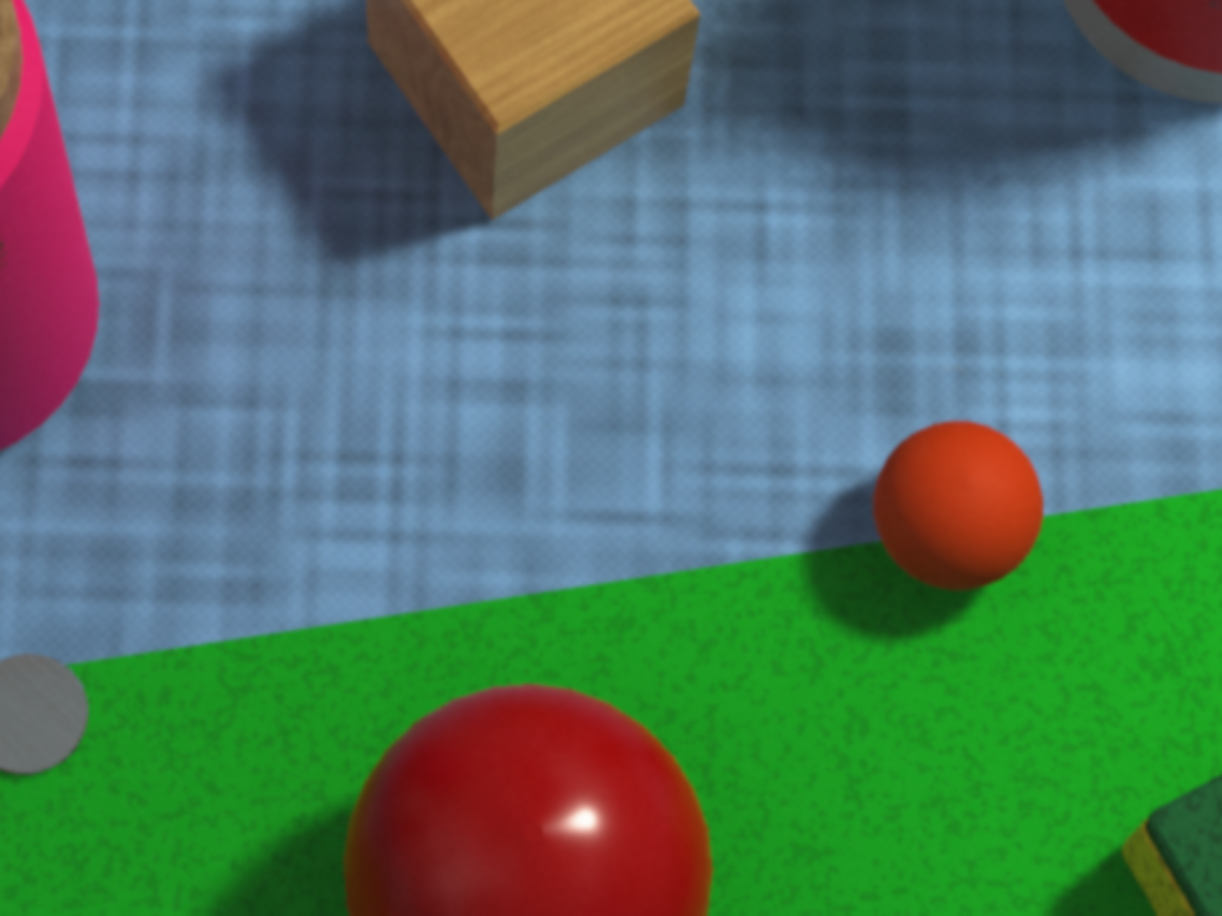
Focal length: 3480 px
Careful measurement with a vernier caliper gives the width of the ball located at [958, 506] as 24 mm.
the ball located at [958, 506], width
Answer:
24 mm.
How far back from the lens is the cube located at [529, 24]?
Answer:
About 514 mm.
